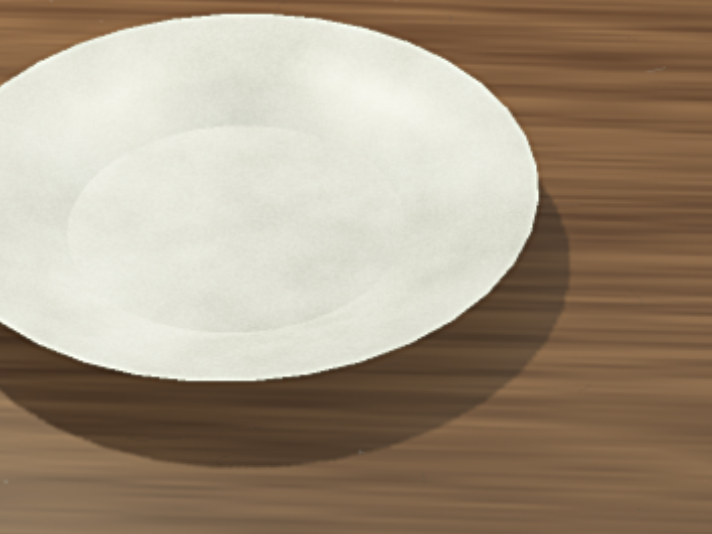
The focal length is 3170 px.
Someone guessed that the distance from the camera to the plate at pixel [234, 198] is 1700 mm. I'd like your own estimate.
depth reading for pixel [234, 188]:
864 mm.
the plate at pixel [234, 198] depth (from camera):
860 mm.
